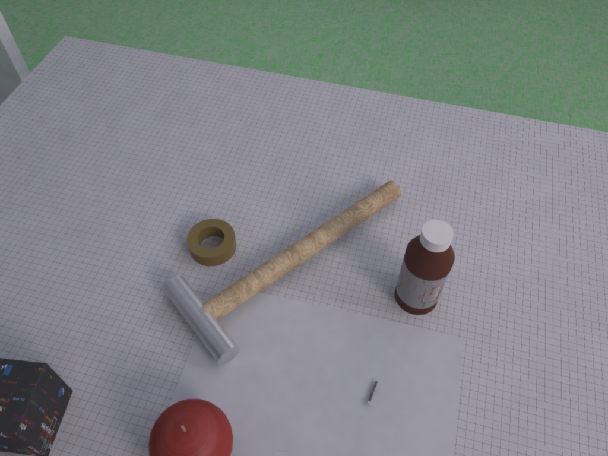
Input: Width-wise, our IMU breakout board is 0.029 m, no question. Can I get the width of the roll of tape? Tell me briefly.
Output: Around 0.056 m, I'd say.
